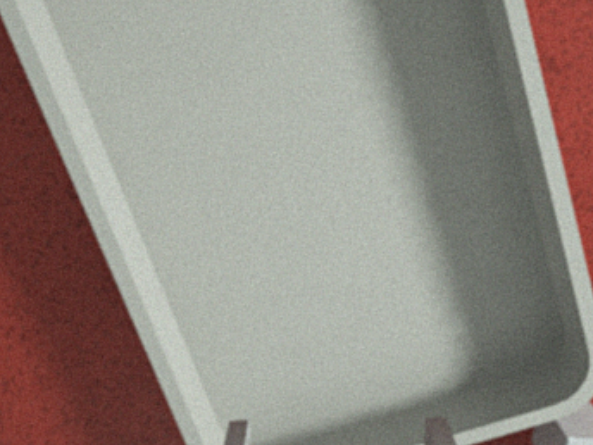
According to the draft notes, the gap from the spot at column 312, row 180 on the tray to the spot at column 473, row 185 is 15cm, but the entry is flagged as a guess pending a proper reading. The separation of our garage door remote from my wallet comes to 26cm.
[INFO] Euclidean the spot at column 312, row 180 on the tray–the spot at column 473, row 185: 7cm
